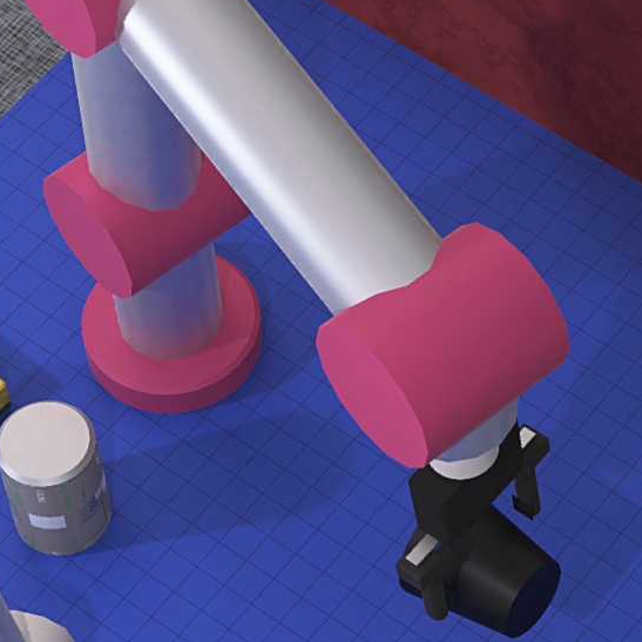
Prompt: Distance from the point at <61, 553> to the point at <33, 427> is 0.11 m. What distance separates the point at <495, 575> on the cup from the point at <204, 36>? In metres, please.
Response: Approx. 0.41 m

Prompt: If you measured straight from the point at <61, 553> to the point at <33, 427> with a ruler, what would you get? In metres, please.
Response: 0.11 m

